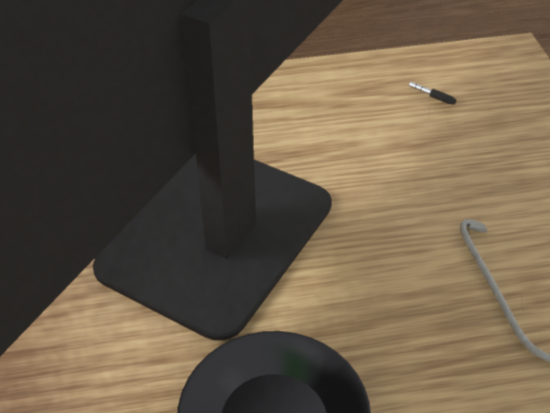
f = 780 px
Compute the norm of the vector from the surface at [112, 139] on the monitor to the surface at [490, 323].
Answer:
about 389 mm
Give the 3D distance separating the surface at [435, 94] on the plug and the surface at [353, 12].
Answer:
about 1627 mm
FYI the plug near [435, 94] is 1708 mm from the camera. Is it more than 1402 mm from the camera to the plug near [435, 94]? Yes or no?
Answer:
yes
